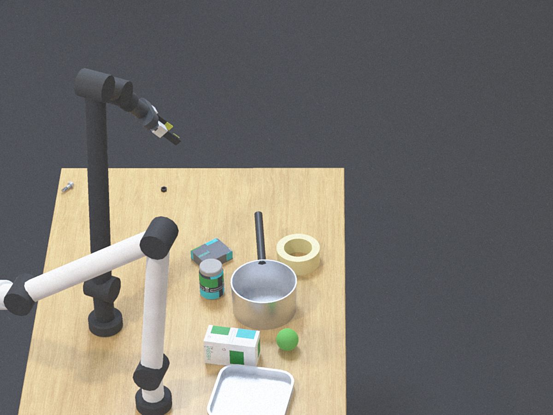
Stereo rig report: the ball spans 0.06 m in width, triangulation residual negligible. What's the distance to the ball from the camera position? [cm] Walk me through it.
Actual span = 6.0 cm (from the question)
Endpoints: (276, 339), (298, 339)
Span in the image = 298 − 276 = 22 px
Focal length ≈ 1940 px
Depth = focal length × actual span / span in the image = 1940 × 6.0 / 22 = 529.1 cm
